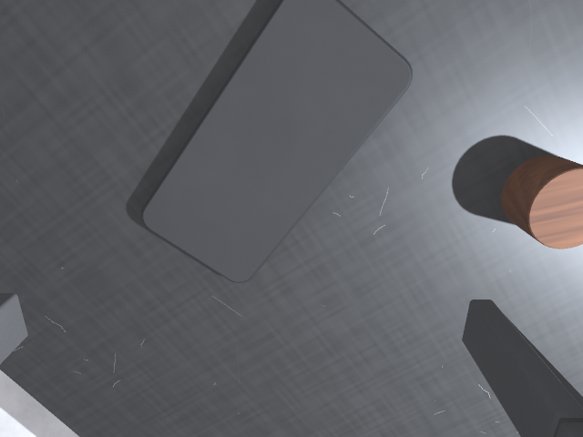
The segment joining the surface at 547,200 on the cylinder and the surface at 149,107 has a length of 21.2 cm.
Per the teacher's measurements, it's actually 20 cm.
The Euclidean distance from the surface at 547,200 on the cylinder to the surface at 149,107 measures 20 cm.
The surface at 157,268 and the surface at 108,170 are 6.2 cm apart.
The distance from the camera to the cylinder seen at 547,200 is 19.3 cm.
